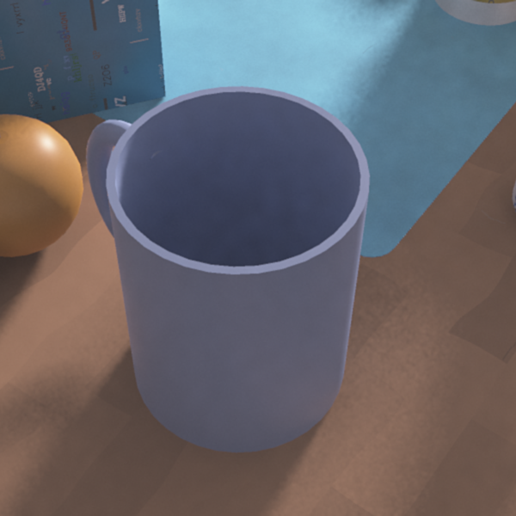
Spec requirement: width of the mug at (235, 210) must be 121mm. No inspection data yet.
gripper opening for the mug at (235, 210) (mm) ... 87
